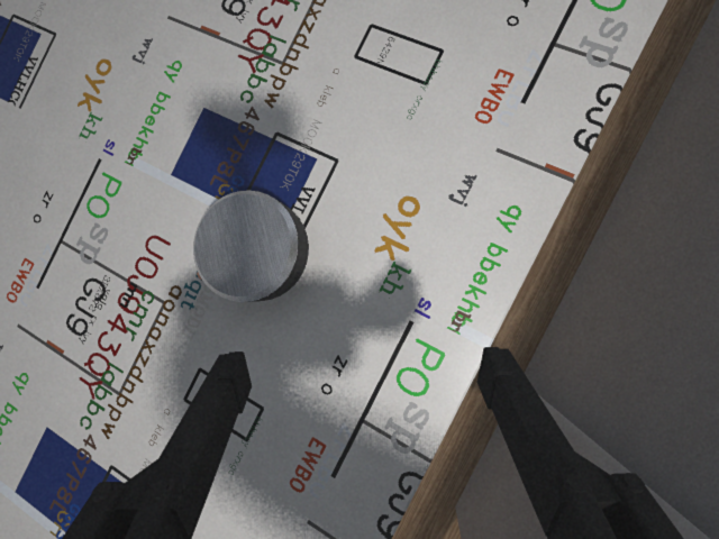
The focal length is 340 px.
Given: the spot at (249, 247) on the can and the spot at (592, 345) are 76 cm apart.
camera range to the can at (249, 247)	25 cm
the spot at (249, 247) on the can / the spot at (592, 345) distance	76 cm
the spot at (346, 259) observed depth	27 cm
